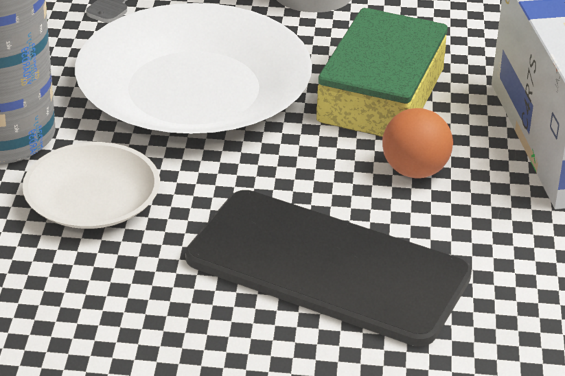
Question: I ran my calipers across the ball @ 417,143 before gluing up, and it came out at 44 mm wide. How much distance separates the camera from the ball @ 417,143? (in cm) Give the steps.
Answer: Actual size = 4.4 cm (given)
Endpoints: (382, 142), (452, 142)
Apparent size = 452 - 382 = 70 px
Focal length: about 1520 px
Distance = focal length * actual size / apparent size = 1520 * 4.4 / 70 = 95.5 cm
